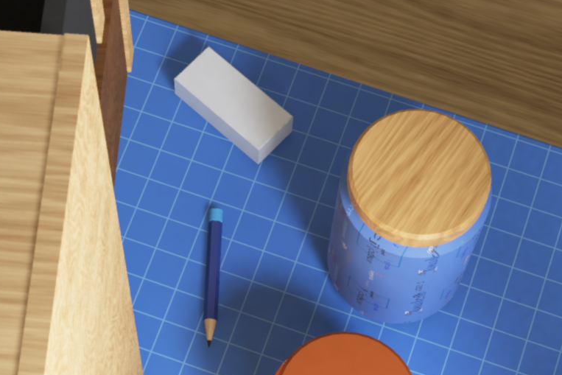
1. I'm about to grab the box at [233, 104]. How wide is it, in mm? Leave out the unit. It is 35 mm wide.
35
